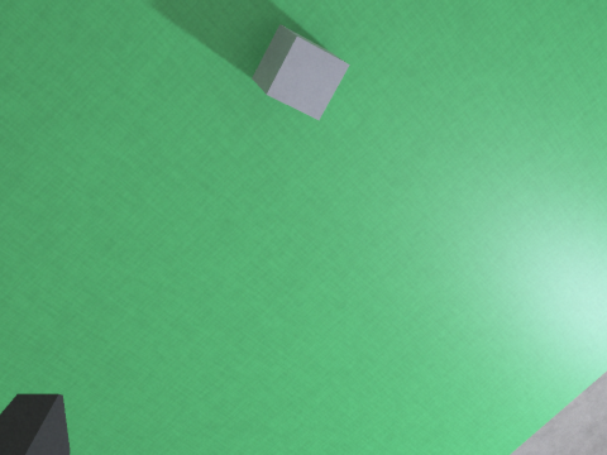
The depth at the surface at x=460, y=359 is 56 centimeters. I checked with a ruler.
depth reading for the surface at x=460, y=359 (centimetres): 56
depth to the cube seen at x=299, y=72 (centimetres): 38.3
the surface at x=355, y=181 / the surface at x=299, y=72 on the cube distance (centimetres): 10.3
